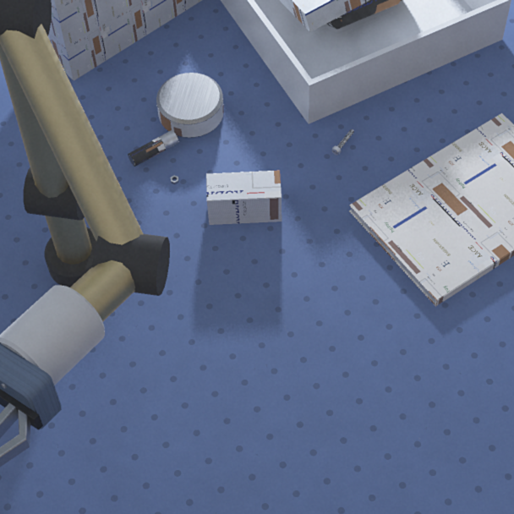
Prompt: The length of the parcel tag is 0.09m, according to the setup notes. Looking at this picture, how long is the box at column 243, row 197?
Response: 0.09m

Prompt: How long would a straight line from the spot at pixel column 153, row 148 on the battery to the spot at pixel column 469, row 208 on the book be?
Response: 0.4m

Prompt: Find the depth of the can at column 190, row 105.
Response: 1.48m

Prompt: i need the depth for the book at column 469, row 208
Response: 1.42m

